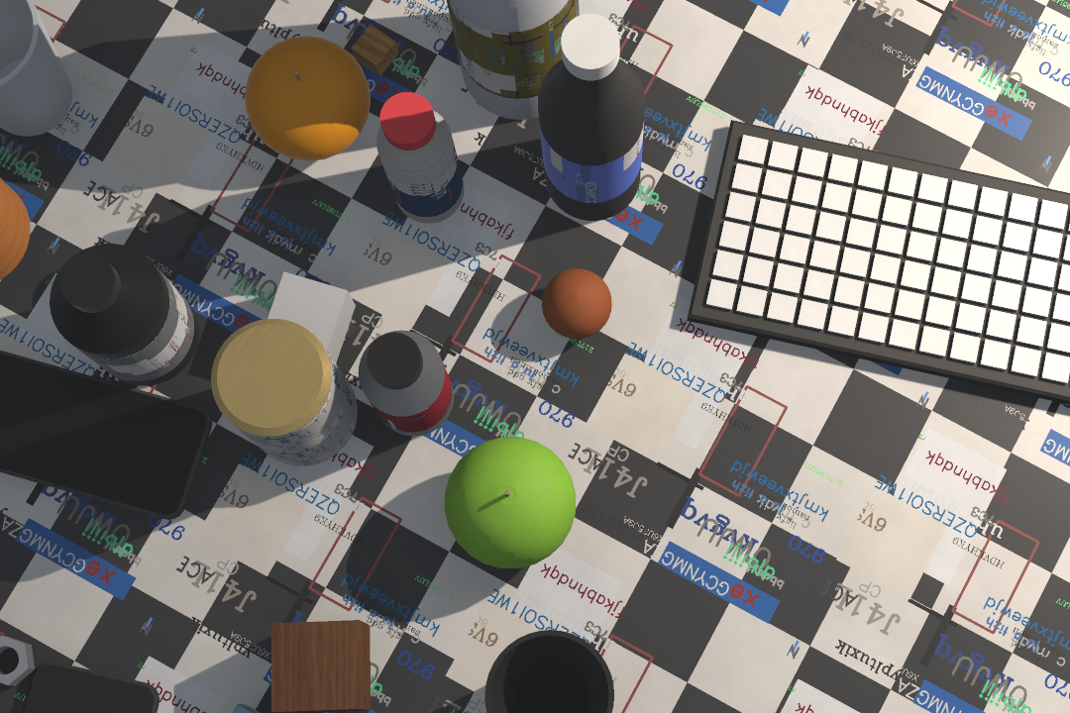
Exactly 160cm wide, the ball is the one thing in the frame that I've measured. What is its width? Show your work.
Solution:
160cm can't be right, so I'll go by the picture.
Distance ~ 113.7 cm
Opposite edges: (542, 303), (611, 303)
Span in pixels = 611 - 542 = 69 px
Focal length ~ 1890 px
Real span = distance * span in pixels / focal length = 113.7 * 69 / 1890 = 4.2 cm
